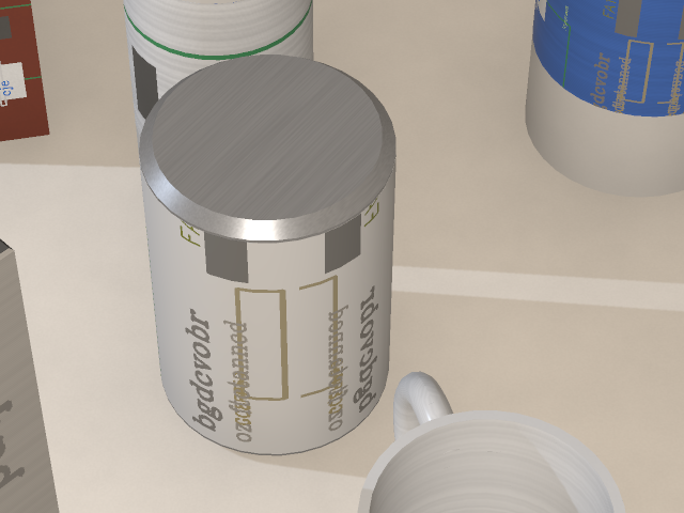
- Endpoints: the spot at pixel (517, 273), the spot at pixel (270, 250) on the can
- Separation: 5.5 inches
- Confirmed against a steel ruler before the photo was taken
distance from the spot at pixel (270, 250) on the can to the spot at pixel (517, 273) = 5.5 inches.
